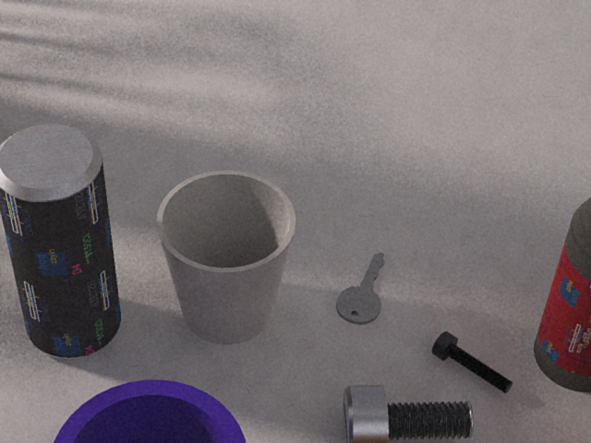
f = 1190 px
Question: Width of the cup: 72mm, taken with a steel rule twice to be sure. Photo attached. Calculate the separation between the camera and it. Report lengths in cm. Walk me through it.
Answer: True size = 7.2 cm (your figure)
Endpoints: (160, 238), (283, 272)
Size in the image = sqrt((283 - 160)**2 + (272 - 238)**2) = 128 px
Distance from the camera = focal length * true size / size in the image = 1190 * 7.2 / 128 = 66.9 cm
